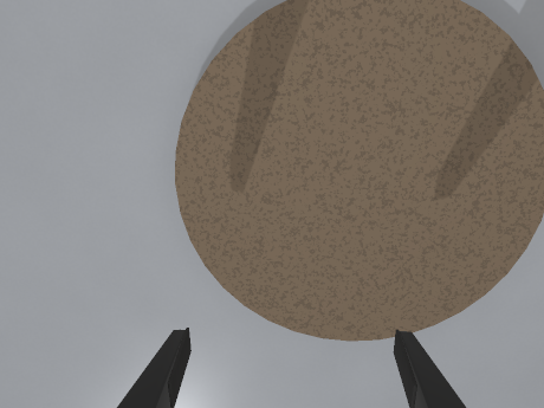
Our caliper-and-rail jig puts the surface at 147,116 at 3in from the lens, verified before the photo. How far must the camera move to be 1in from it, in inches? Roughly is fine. 2in
